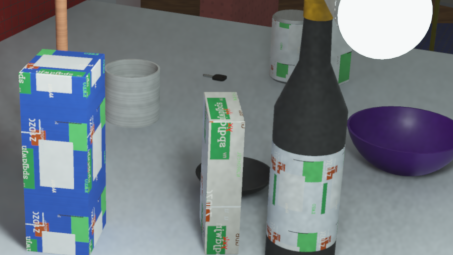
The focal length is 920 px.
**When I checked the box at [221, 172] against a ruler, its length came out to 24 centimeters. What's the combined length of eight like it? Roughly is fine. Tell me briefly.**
It works out to 192 centimeters.

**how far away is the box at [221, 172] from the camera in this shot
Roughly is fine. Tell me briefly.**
That's 132 centimeters.

